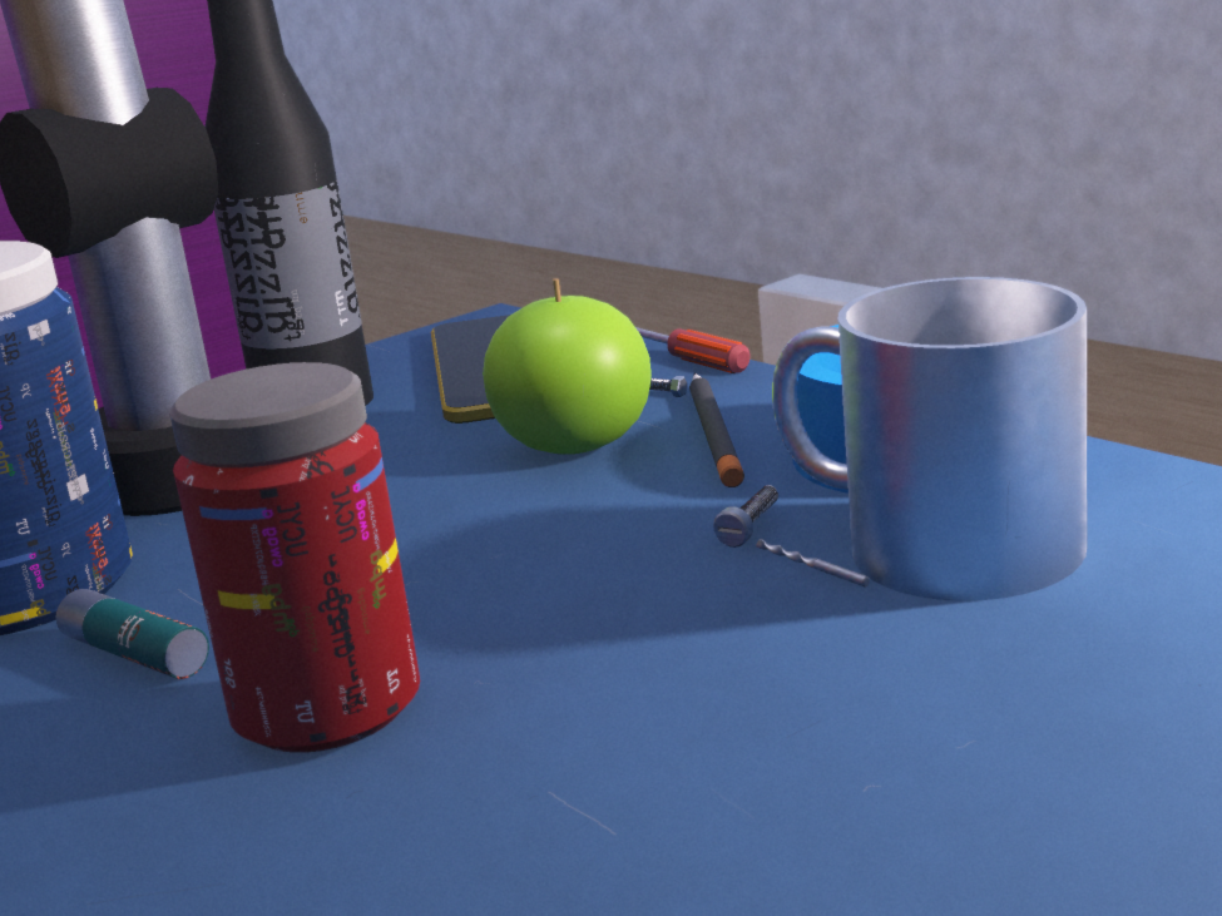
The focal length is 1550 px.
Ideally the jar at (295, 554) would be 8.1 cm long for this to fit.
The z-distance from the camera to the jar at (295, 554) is 45.7 cm.
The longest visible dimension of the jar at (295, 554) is 11.9 cm.
